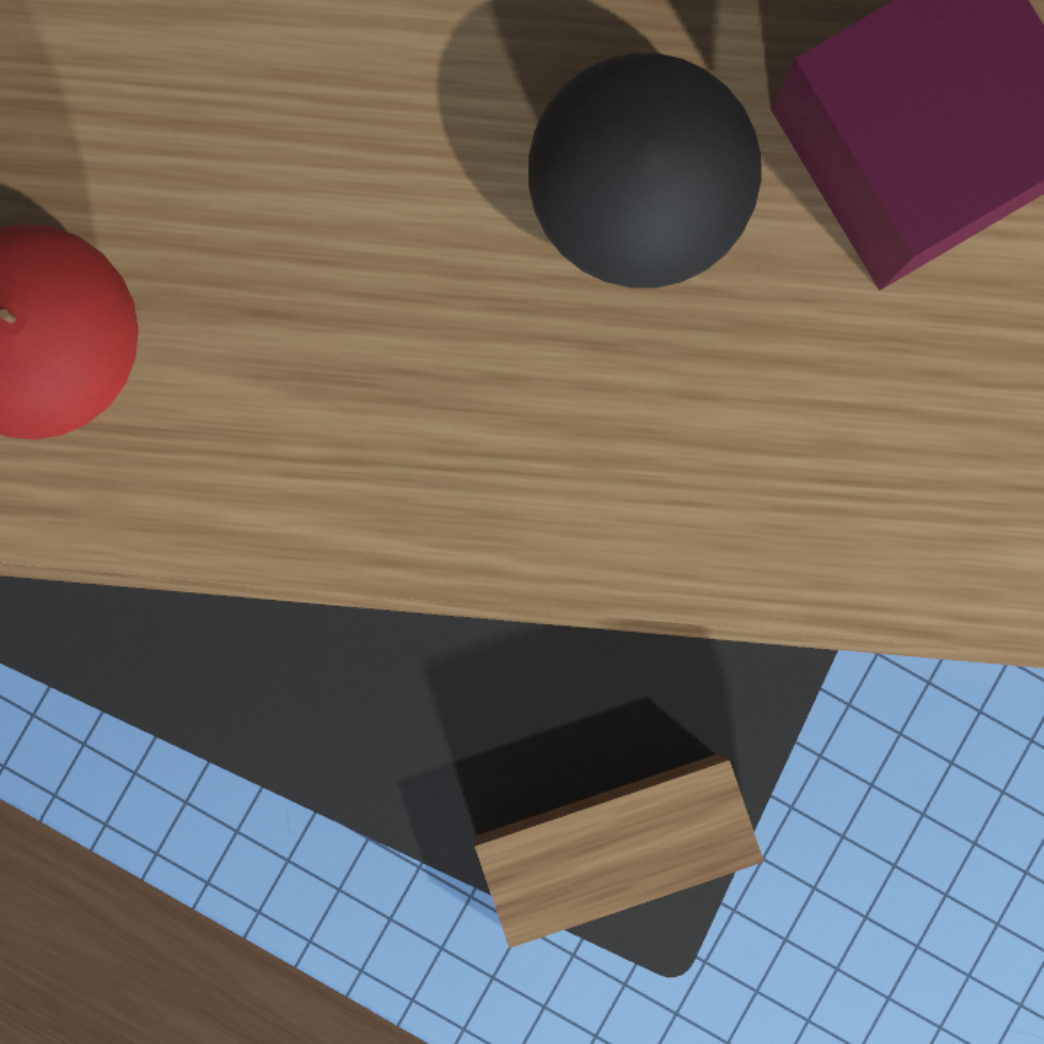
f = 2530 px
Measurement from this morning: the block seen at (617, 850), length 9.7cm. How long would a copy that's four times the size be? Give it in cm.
38.8cm
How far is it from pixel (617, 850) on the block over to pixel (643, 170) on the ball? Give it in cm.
31.2cm
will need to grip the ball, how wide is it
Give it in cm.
6.4cm
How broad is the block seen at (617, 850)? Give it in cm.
4.1cm
